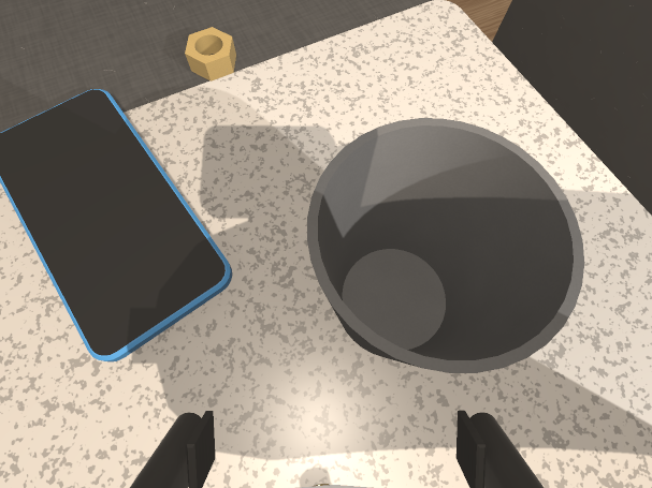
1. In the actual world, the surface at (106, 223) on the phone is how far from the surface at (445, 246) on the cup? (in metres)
Around 0.161 meters
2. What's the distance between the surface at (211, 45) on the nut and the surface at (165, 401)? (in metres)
Around 0.202 meters
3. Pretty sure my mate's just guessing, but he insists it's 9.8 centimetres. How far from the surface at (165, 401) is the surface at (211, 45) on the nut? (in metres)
Around 0.202 meters
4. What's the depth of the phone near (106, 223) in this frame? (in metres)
Around 0.192 meters
